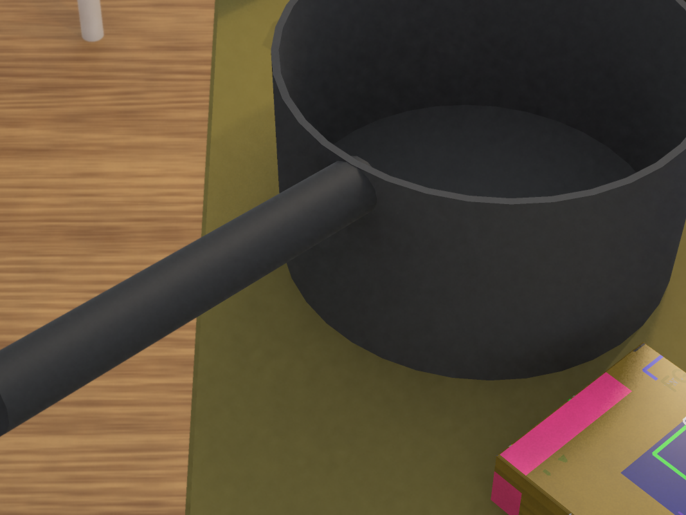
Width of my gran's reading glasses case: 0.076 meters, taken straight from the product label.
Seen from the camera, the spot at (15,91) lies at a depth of 1.983 meters.
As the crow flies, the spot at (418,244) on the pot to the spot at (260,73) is 0.208 meters.
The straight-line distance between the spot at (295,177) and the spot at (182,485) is 0.997 meters.
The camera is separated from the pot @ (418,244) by 0.569 meters.
